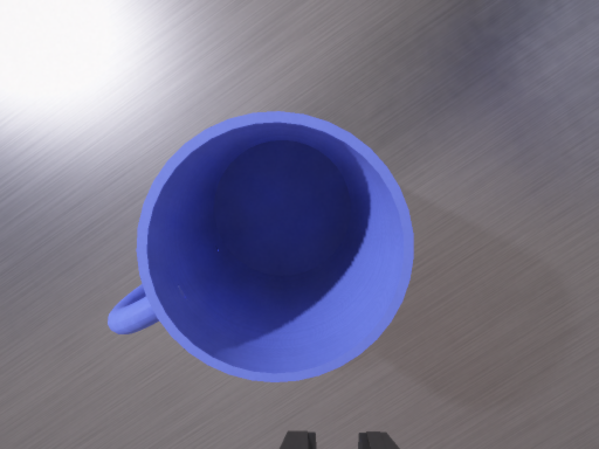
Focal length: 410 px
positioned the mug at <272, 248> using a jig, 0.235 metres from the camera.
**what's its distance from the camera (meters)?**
0.235 metres.

